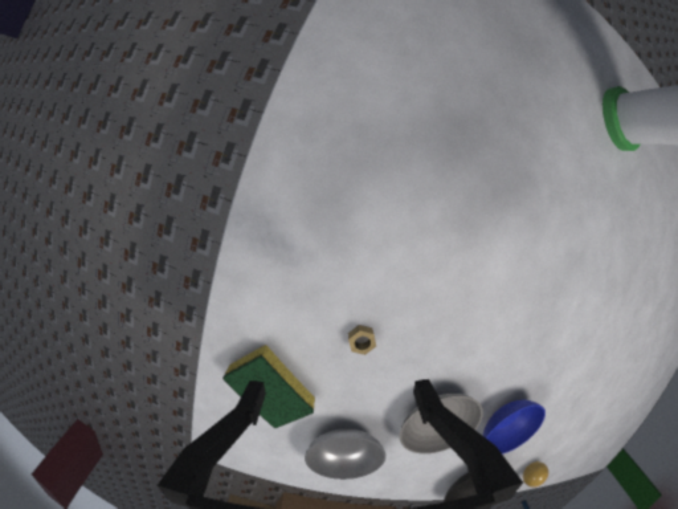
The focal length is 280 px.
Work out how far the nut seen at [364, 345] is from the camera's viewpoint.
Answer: 28 centimetres.
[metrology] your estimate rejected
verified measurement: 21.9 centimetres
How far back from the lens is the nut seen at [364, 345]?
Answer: 21.9 centimetres.
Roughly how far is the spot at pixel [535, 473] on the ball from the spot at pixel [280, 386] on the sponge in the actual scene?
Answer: 41.2 centimetres.
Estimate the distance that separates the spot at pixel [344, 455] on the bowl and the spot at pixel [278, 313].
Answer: 18.4 centimetres.
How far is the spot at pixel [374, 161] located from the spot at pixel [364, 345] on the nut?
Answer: 14 centimetres.
